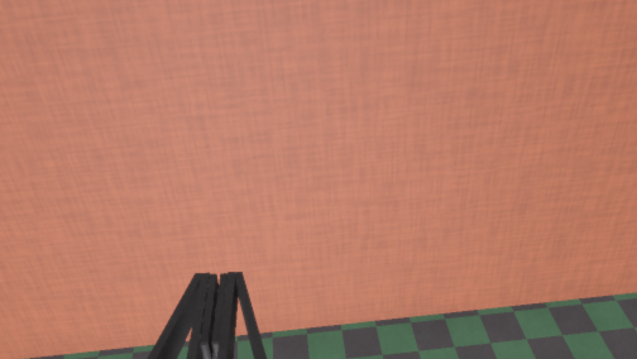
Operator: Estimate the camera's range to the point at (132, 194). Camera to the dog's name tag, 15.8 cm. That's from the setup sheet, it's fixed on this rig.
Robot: Close to 47.5 cm.
